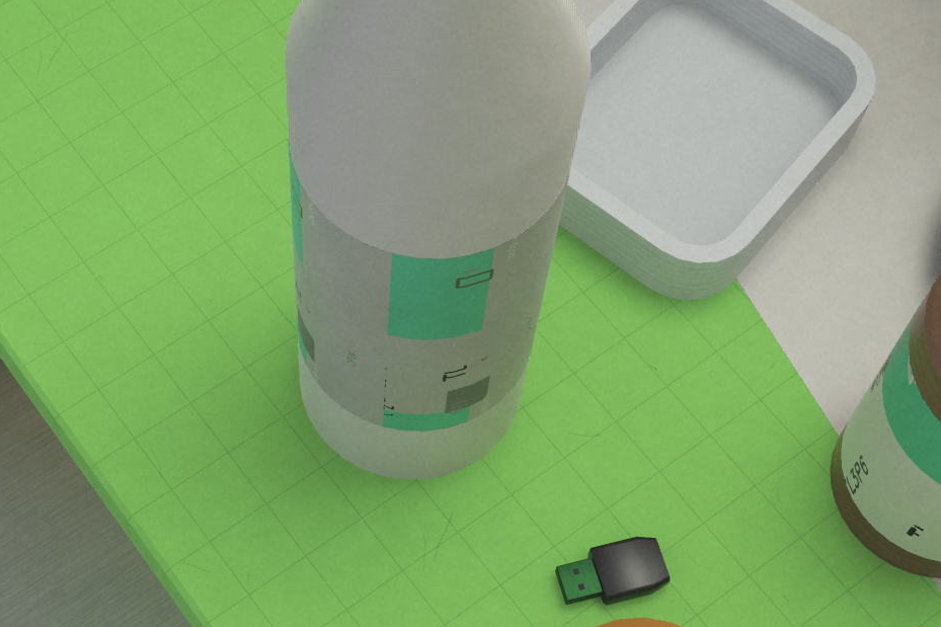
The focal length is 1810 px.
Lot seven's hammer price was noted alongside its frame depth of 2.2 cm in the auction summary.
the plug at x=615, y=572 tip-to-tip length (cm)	3.4
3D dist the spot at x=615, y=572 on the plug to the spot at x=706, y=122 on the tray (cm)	18
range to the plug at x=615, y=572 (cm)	57.5
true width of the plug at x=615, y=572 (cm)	1.9
